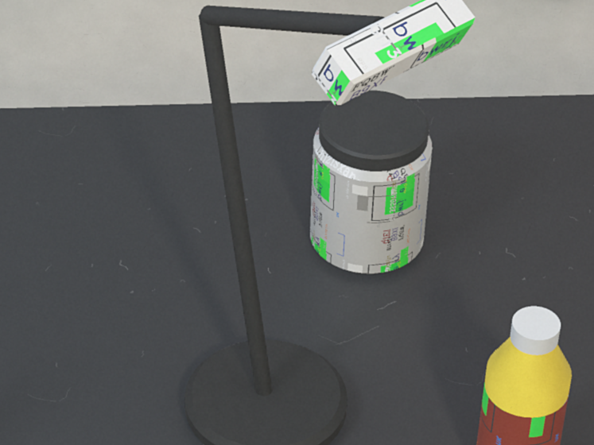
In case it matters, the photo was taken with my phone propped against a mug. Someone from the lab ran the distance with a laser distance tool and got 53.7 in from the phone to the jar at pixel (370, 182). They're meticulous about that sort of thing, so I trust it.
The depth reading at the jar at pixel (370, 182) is 53.7 in.
